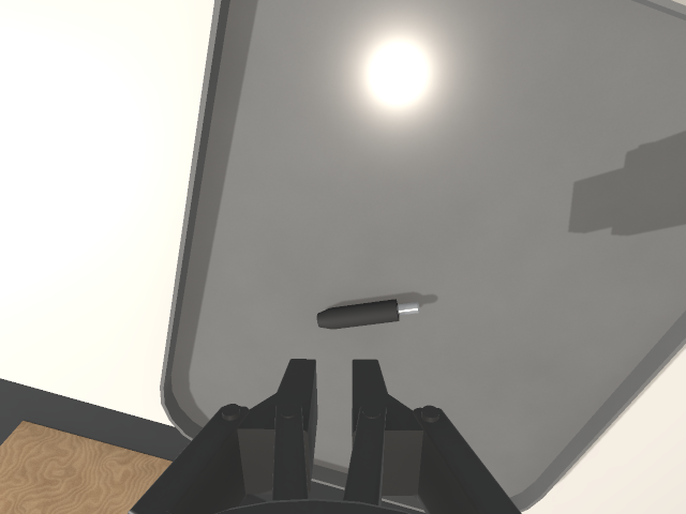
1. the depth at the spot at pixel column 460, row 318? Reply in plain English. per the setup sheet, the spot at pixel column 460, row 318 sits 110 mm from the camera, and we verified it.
Seen from the camera, the spot at pixel column 460, row 318 lies at a depth of 110 mm.
